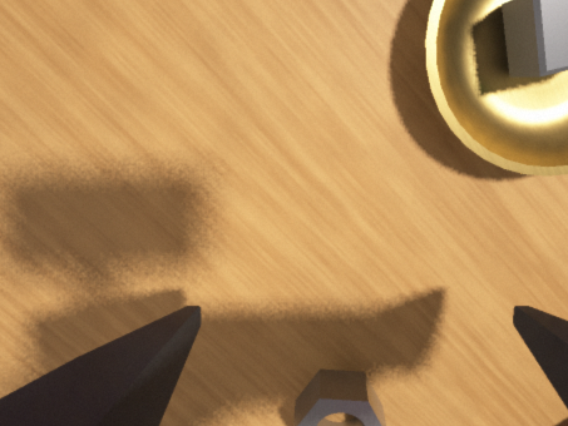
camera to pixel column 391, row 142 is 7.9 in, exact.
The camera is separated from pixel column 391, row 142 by 7.9 in.
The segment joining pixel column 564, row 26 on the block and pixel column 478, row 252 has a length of 4.4 in.
